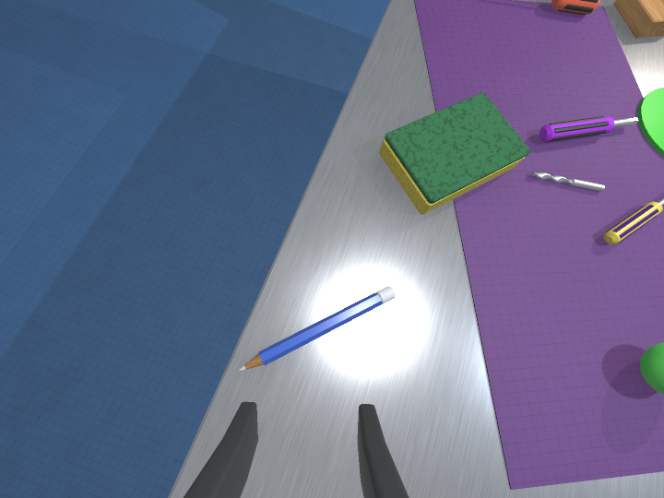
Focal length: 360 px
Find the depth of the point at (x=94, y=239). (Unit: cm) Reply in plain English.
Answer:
In camera coordinates, the point at (x=94, y=239) has a depth of 94 cm.
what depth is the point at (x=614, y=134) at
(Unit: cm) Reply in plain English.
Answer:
The point at (x=614, y=134) is at a depth of 36 cm.
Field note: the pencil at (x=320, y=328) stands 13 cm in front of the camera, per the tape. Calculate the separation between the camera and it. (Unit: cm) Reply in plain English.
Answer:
Relative to the camera, the pencil at (x=320, y=328) sits at a depth of 13 cm.
